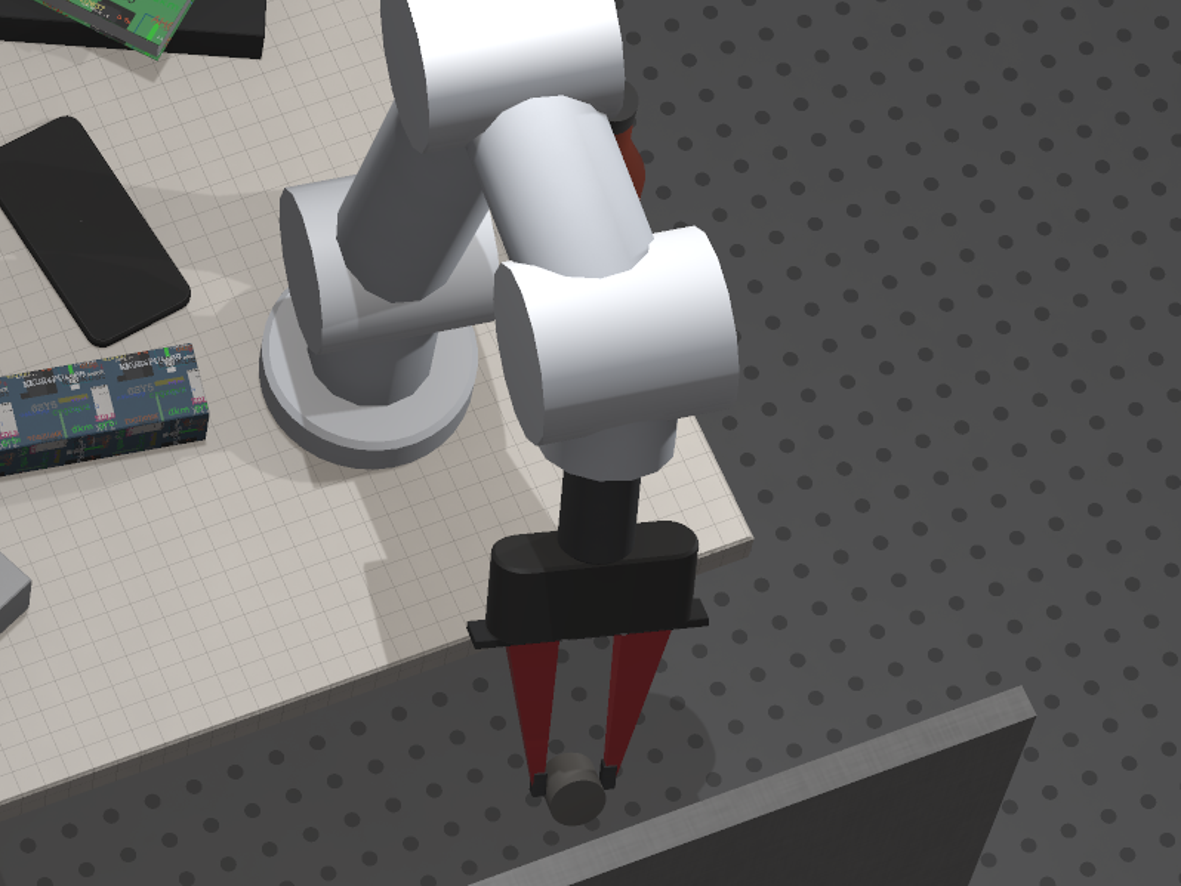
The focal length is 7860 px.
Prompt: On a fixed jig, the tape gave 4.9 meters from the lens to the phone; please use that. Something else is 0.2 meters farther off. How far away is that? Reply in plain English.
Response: That would be 5.1 meters.

